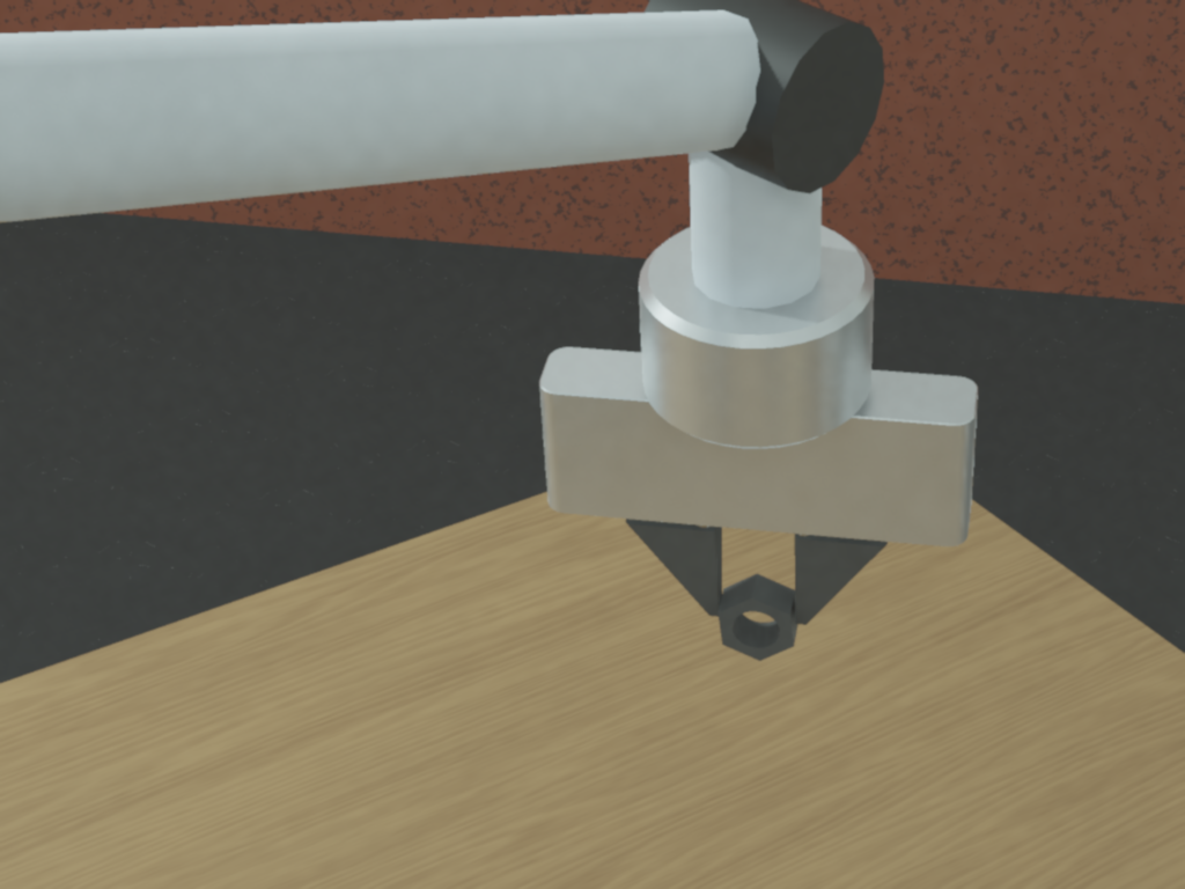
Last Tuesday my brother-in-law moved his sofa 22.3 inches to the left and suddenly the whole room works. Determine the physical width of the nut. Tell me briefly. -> 1.1 inches, roughly.
